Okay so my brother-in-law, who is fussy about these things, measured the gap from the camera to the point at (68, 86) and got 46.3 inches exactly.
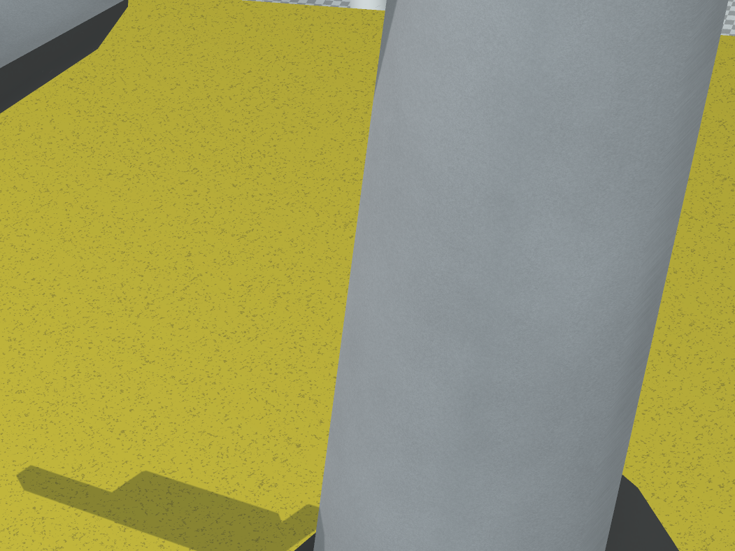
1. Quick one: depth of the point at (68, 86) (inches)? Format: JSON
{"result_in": 46.3}
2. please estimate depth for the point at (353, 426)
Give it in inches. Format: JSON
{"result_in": 25.2}
